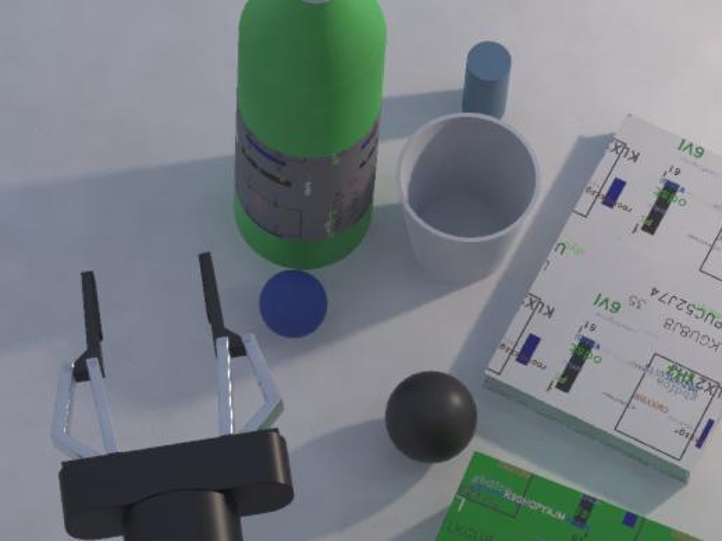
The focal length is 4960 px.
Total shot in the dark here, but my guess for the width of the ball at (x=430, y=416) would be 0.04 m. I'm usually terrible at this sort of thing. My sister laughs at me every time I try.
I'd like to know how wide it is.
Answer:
0.06 m
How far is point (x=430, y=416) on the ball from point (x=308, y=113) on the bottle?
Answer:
0.22 m
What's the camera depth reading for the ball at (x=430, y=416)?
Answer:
3.02 m
